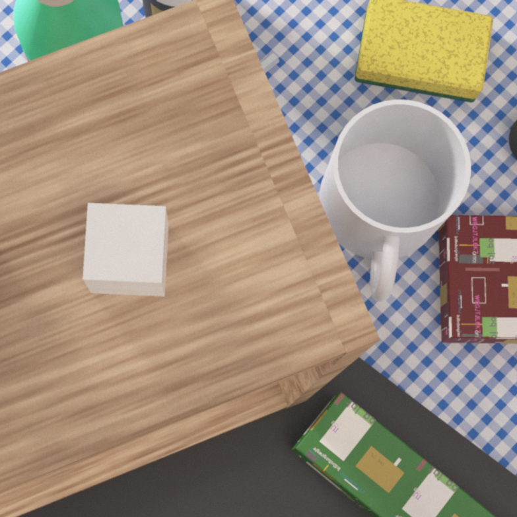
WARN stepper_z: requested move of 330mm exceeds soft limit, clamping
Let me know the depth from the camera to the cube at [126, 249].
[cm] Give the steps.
Real span ≈ 2.9 cm
Edges: (85, 247), (166, 251)
Span in the image = √((166 − 85)² + (251 − 247)²) = 81 px
Focal length ≈ 1050 px
Depth = focal length × real span / span in the image = 1050 × 2.9 / 81 = 37.6 cm
